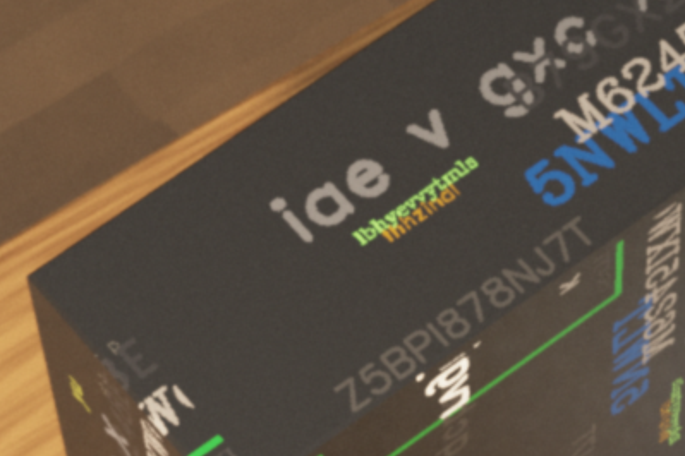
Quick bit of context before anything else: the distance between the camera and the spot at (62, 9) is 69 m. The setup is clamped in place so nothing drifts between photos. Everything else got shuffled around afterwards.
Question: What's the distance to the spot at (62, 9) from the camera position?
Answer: It looks closer to 69.2 inches, so I'd double-check that 69 m.

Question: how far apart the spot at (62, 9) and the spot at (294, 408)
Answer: Approximately 44.4 inches.

